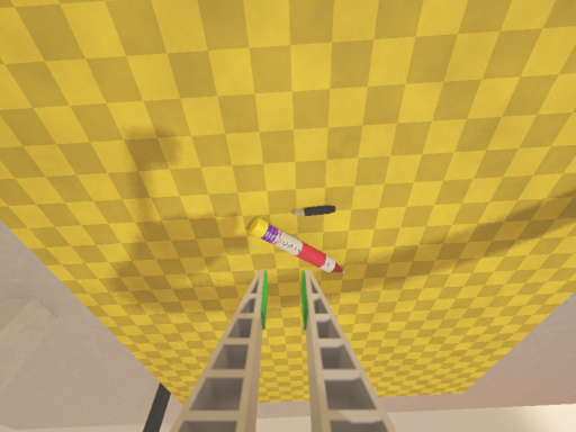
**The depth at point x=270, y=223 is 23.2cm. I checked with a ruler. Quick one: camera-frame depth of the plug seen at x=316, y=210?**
21.5cm

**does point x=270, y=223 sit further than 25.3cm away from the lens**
No

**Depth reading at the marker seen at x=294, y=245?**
23cm

